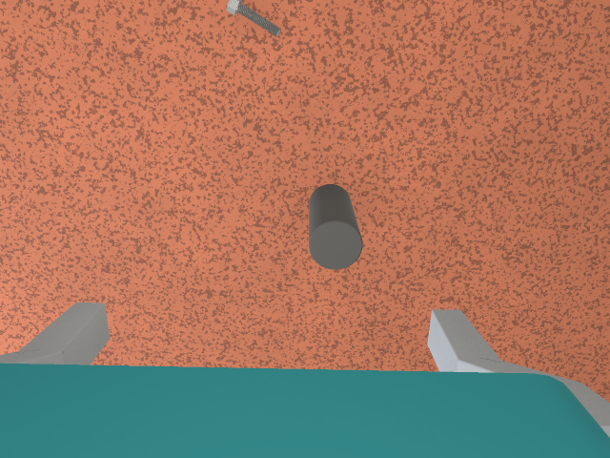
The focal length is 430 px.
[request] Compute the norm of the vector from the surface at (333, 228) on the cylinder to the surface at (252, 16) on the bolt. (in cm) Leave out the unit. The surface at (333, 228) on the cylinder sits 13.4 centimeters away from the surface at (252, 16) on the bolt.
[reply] 13.4
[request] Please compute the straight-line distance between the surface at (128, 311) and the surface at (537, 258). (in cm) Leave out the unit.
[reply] 31.1
